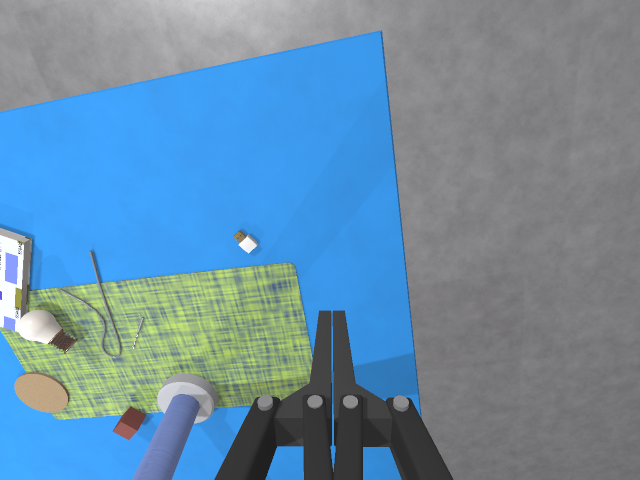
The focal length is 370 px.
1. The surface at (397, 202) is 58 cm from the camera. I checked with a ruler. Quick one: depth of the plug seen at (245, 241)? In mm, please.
It's 607 millimeters away.
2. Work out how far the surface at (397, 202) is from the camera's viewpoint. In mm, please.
It's 580 millimeters, as stated.
